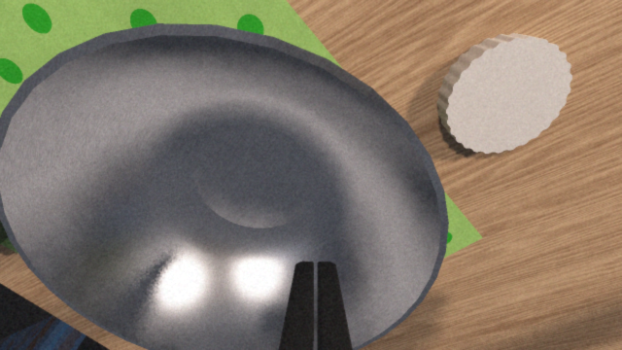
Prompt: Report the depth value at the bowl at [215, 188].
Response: 19.2 cm

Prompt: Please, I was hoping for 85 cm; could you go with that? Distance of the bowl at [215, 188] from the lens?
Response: 19.2 cm

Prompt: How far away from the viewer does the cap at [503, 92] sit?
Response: 14.8 cm

